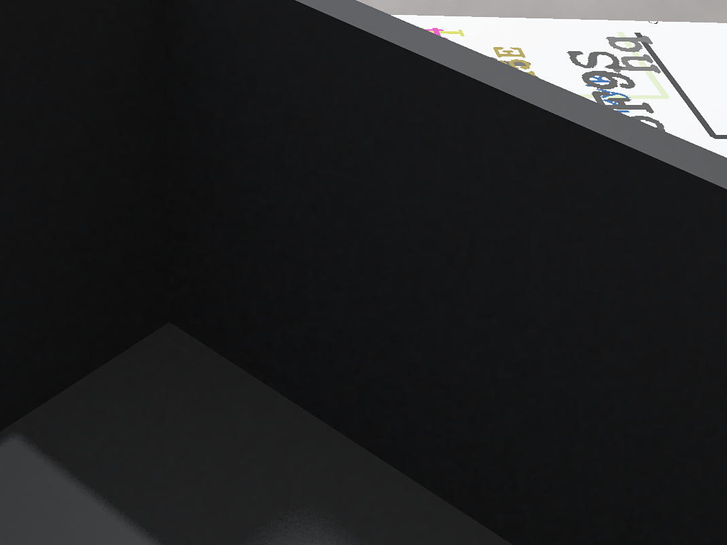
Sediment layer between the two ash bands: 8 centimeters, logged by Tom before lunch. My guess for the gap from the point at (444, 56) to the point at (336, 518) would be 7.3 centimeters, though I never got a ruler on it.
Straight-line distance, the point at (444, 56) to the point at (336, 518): 12 centimeters.
